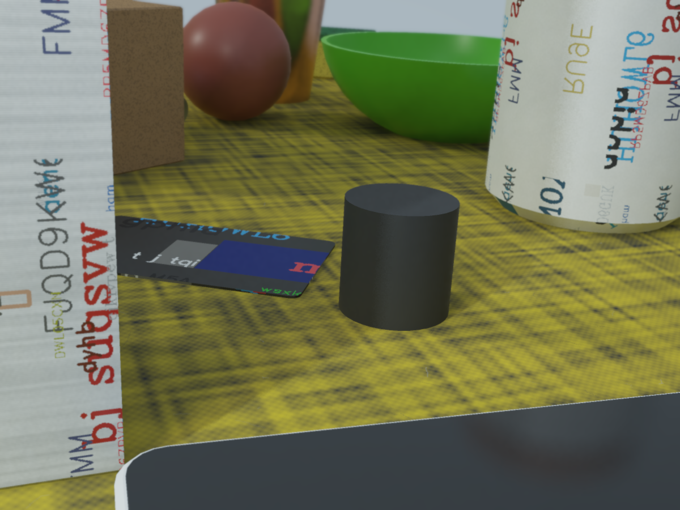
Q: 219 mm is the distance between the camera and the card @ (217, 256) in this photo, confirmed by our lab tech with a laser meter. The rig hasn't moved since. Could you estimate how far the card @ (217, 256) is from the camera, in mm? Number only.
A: 219
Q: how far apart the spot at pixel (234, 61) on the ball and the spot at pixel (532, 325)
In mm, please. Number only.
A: 205
